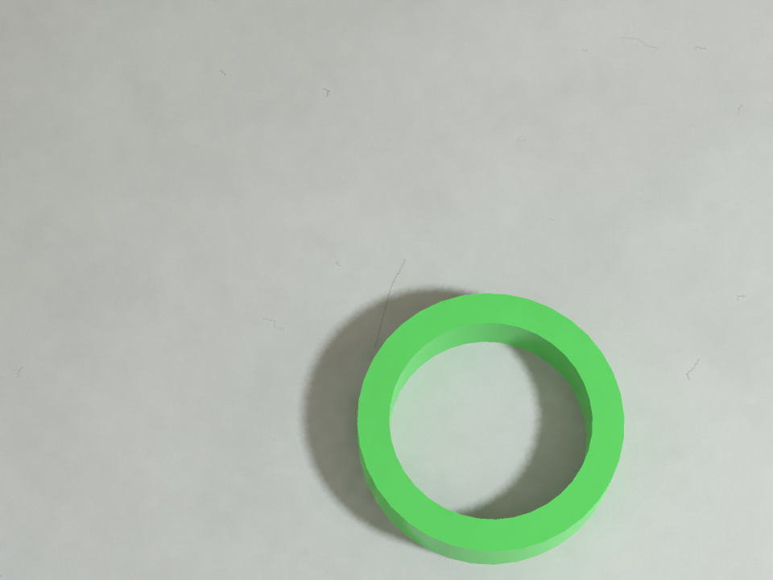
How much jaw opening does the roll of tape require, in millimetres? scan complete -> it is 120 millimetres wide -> 120 millimetres
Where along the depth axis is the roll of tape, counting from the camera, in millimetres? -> 975 millimetres
